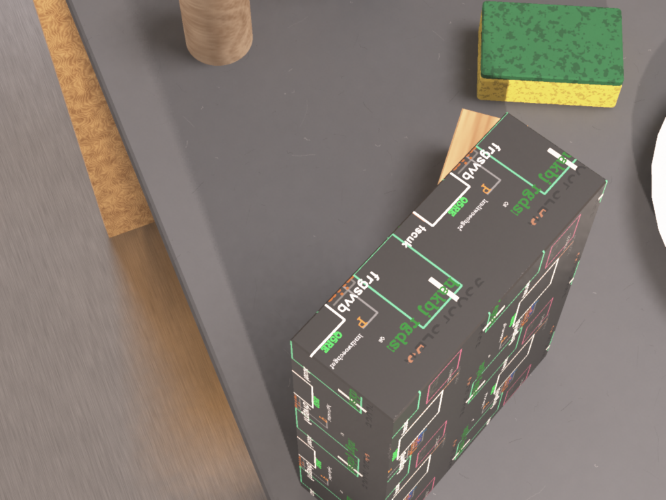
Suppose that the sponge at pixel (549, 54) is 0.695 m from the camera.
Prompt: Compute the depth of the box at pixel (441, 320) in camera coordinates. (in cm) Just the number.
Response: 47.1

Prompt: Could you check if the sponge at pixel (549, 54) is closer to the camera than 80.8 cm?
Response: yes

